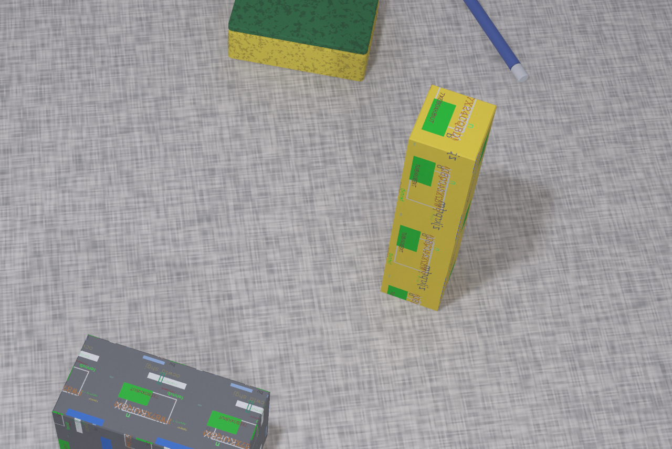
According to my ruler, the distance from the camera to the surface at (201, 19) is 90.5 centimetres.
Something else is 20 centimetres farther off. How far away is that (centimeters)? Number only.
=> 110.5
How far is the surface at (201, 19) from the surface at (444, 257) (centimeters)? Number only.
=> 25
